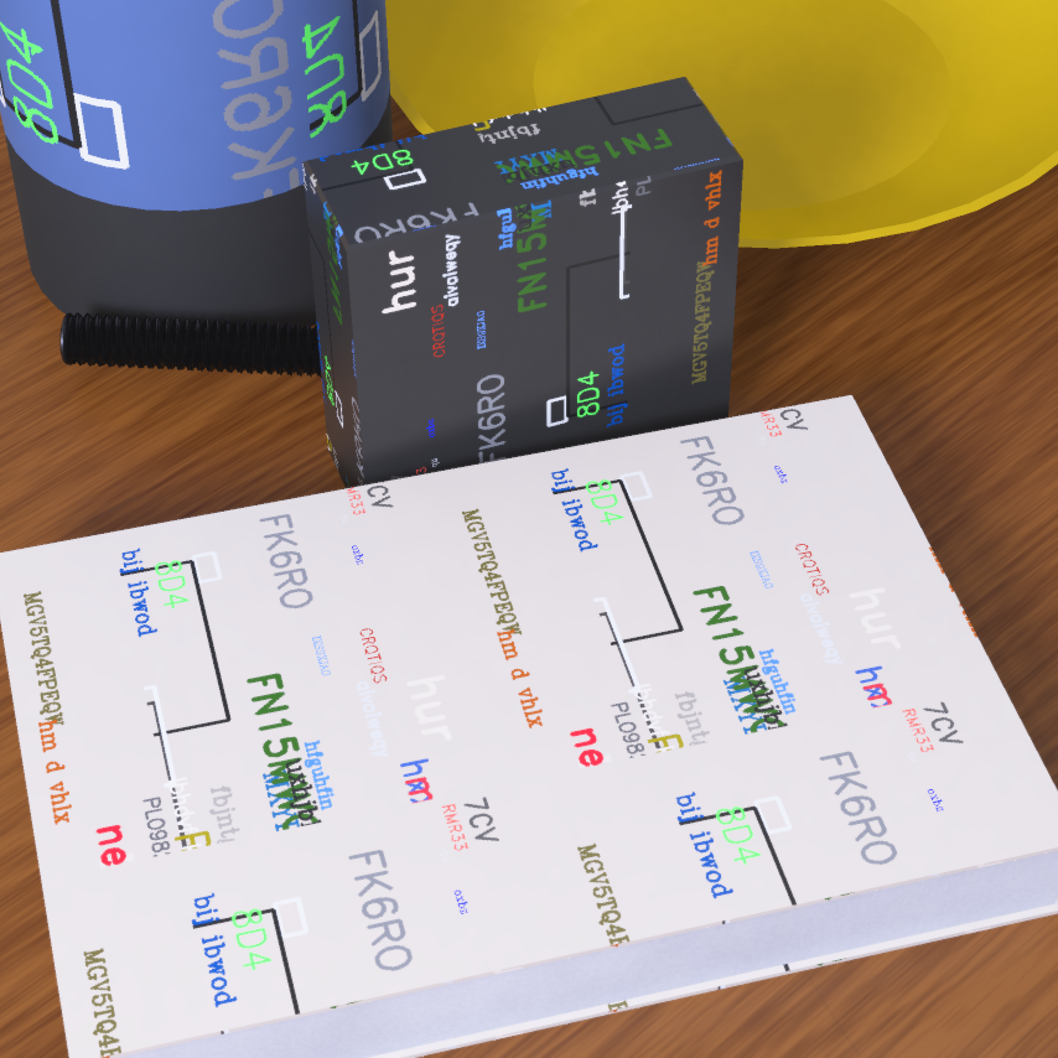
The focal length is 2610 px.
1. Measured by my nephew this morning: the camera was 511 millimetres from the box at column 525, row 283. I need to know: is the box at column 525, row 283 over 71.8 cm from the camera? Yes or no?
no
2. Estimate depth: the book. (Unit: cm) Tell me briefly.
47.8 cm from the camera.
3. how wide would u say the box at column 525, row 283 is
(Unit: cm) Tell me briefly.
8.6 cm
